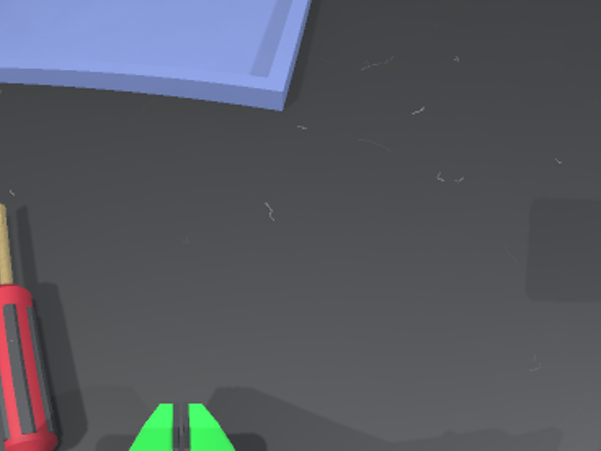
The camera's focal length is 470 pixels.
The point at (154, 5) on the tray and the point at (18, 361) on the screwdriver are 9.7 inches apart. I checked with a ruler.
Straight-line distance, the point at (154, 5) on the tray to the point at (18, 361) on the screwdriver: 9.7 inches.
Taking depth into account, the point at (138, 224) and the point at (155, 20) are 6.1 inches apart.
